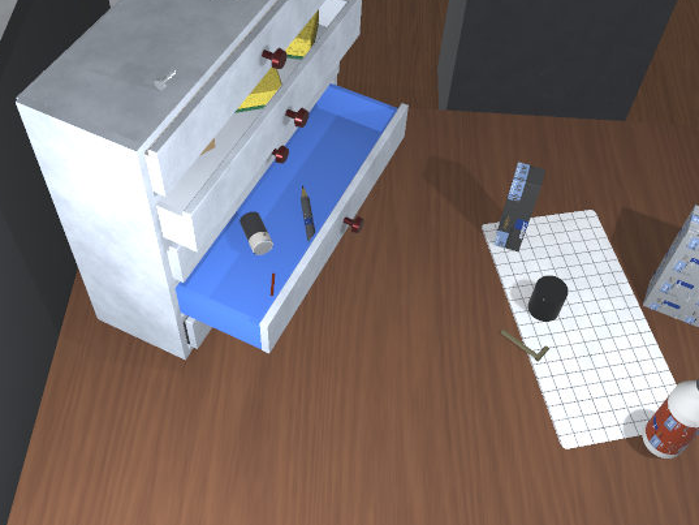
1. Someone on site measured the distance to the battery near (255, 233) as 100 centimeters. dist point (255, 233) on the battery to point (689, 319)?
I get 56.5 centimeters.
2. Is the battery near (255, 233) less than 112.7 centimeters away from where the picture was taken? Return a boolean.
true
